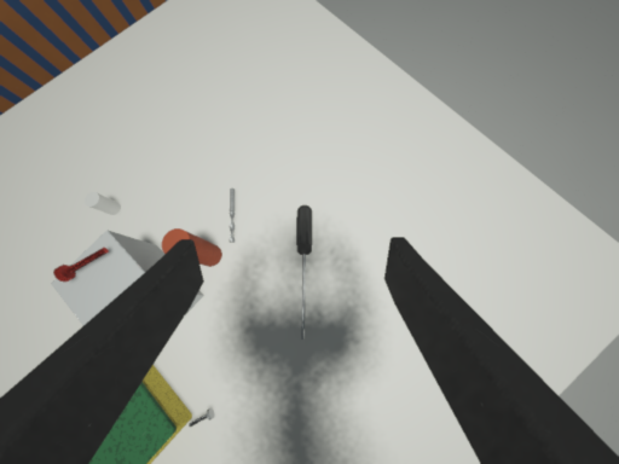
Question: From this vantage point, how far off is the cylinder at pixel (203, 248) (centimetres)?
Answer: approx. 25.9 cm

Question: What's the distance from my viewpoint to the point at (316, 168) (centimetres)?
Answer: approx. 31.9 cm

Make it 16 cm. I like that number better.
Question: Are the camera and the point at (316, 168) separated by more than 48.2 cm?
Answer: nope

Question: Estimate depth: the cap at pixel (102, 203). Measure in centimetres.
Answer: approx. 30.3 cm

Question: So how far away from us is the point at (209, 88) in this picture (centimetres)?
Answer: approx. 36.2 cm

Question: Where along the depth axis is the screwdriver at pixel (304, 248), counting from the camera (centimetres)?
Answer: approx. 27.9 cm

